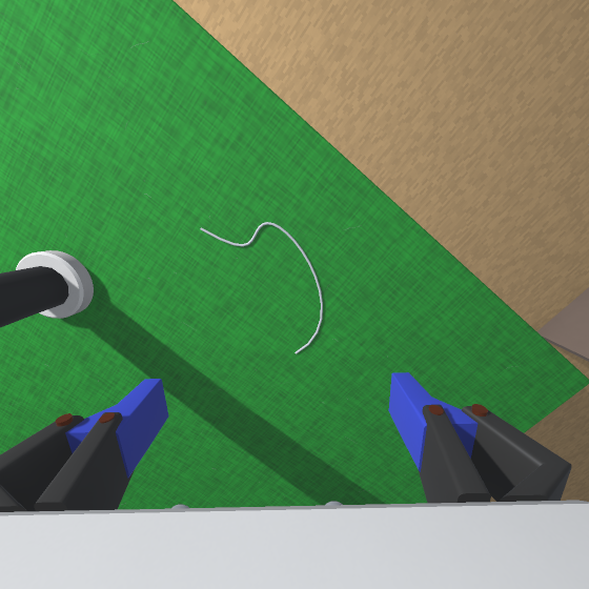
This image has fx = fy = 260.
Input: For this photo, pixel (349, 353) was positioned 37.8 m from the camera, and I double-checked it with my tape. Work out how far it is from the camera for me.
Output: I think there's been a mix-up: it looks like 37.8 centimetres, not 37.8 m.
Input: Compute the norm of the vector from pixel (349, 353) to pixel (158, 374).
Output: 28.8 centimetres
